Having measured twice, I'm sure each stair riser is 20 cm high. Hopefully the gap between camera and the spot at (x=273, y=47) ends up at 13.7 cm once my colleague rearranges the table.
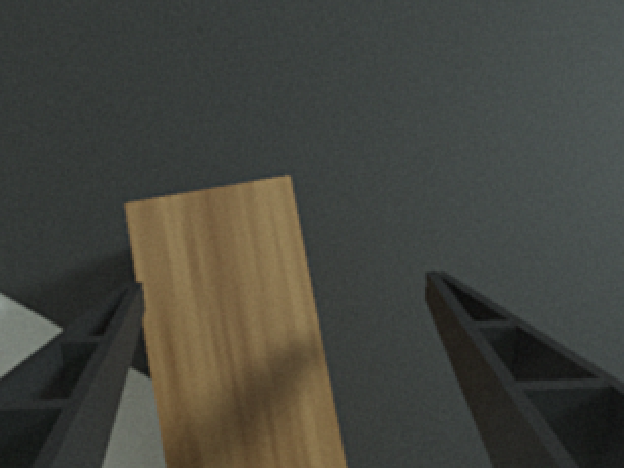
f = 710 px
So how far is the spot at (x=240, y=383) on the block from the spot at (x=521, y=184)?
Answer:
12.2 cm
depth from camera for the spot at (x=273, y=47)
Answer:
23.9 cm
